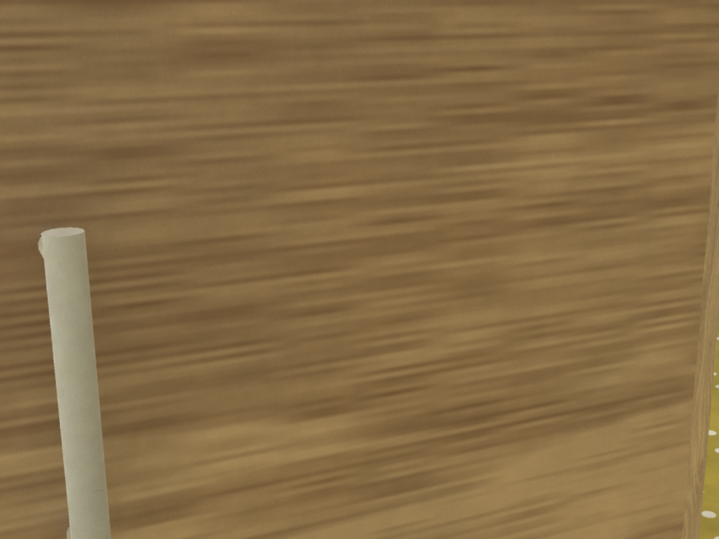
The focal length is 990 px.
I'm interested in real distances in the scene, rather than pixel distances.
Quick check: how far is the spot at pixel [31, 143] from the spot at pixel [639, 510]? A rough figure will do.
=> ~11 in.
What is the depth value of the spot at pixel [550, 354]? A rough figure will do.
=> ~15 in.
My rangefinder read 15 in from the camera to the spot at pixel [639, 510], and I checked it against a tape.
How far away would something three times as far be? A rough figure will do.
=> 45 in.
